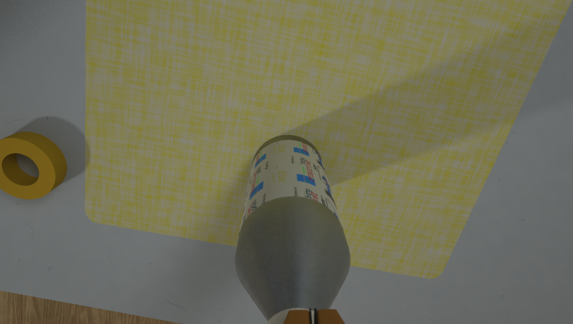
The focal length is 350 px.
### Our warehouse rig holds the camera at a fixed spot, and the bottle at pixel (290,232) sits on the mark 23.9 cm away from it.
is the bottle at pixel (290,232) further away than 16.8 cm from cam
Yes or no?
Yes

